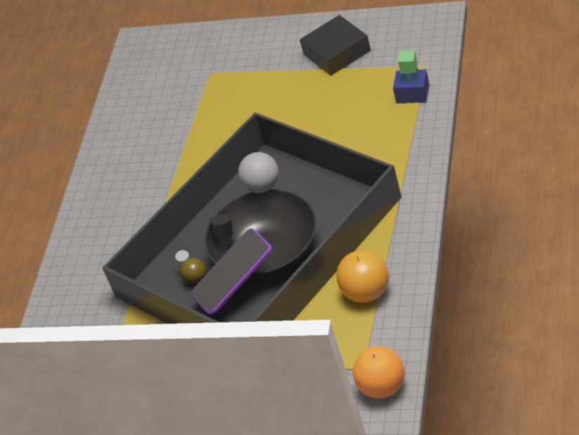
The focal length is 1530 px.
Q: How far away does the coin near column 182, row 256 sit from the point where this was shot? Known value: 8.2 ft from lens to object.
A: That's given as 8.2 ft.
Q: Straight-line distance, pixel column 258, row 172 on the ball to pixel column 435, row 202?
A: I get 1 ft.
